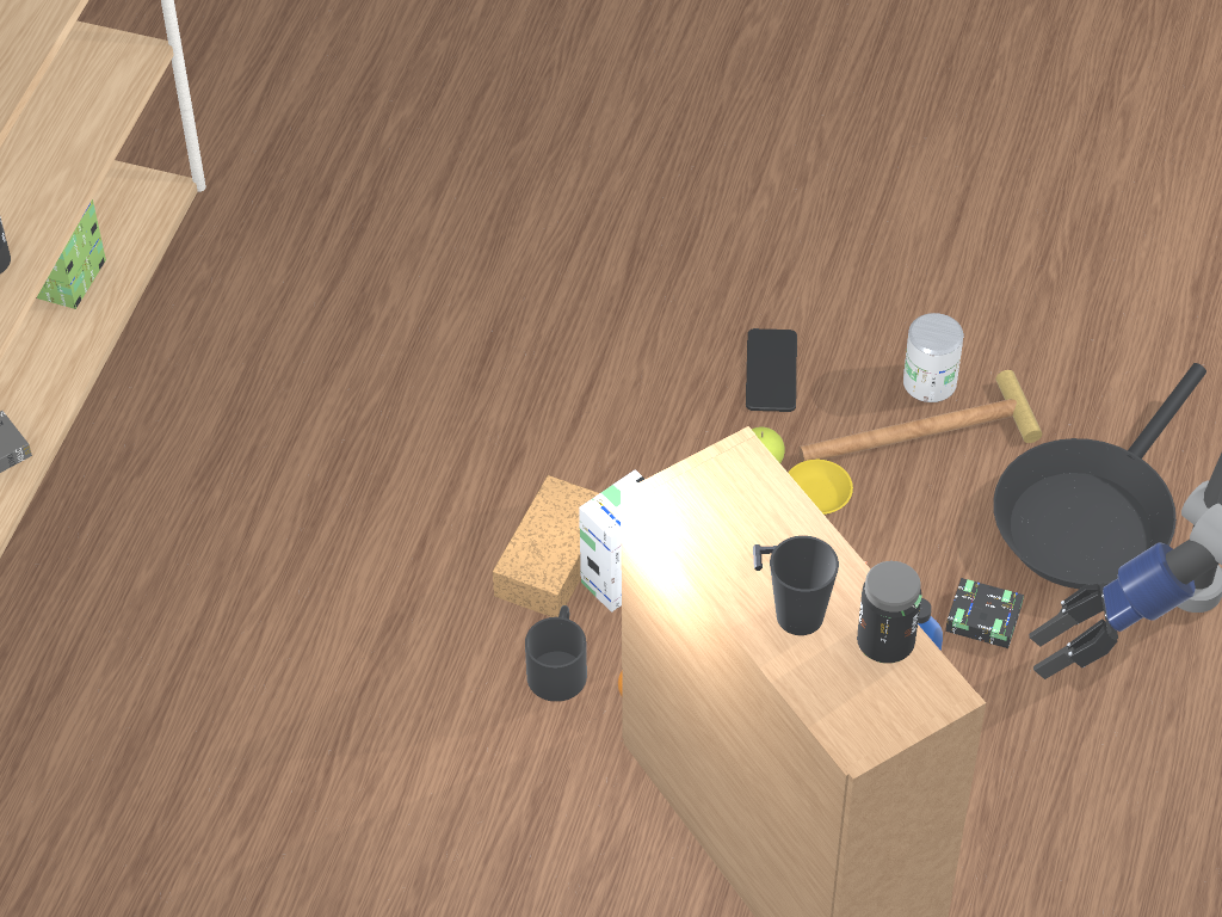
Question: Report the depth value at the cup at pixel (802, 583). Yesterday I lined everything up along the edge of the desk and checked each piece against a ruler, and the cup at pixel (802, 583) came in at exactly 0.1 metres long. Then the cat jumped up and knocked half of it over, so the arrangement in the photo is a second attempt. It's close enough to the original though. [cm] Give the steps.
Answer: Physical size = 10.0 cm (your figure)
Edge pixels: (804, 536), (804, 634)
Size in the image = 634 - 536 = 98 px
Focal length ≈ 2880 px
Depth = focal length × physical size / size in the image = 2880 × 10.0 / 98 = 293.9 cm
